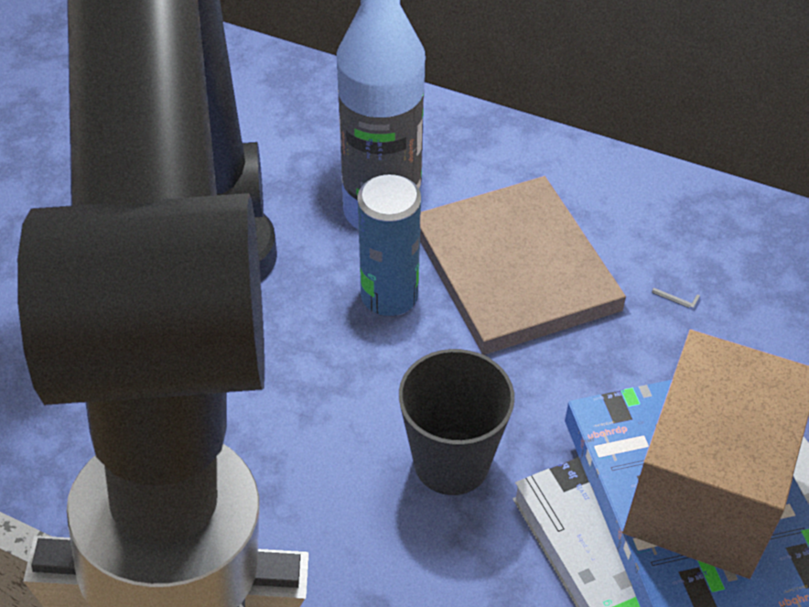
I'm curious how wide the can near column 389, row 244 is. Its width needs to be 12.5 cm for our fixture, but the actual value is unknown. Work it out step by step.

Depth ≈ 104.8 cm
Endpoints: (359, 245), (419, 245)
Size in pixels = 419 − 359 = 60 px
Focal length ≈ 1220 px
Real size = depth × size in pixels ÷ focal length = 104.8 × 60 ÷ 1220 = 5.2 cm
